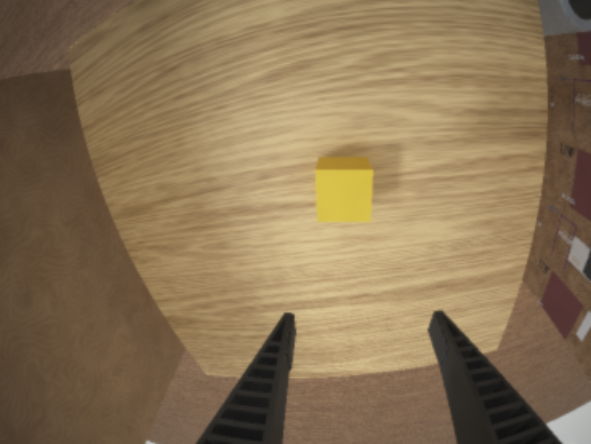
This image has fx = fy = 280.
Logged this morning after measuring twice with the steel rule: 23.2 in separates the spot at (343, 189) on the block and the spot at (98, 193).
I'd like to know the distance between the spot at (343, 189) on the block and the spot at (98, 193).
It comes to 23.2 in.
